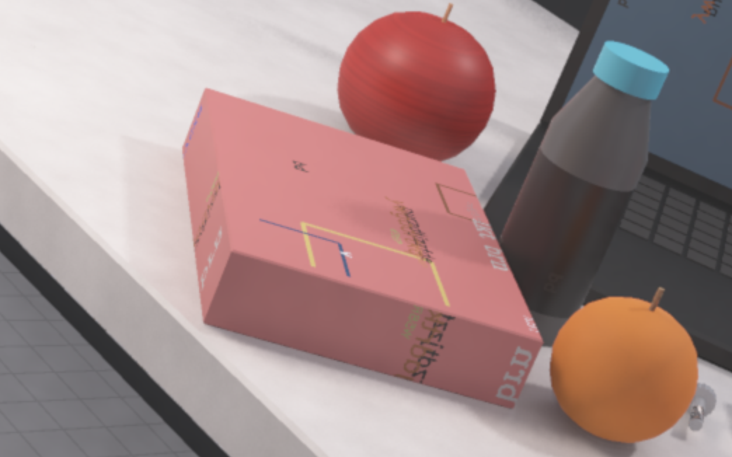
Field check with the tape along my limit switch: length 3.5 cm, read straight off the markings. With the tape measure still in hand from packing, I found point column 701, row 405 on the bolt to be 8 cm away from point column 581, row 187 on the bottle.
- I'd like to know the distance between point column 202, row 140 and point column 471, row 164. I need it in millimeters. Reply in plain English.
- It comes to 170 mm.
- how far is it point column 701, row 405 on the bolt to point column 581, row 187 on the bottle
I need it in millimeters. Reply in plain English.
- The stated value is 80 mm.
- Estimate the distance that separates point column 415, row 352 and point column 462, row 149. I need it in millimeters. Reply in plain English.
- It comes to 186 mm.
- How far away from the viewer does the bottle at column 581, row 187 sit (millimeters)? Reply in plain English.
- Depth: 623 mm.
